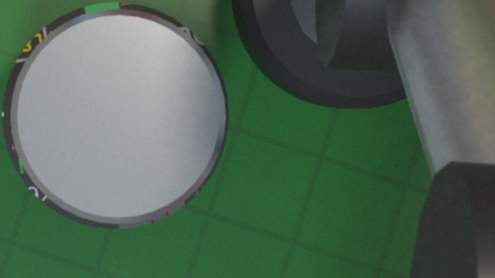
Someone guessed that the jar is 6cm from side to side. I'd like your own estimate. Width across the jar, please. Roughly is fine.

7cm.

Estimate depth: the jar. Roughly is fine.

59cm.

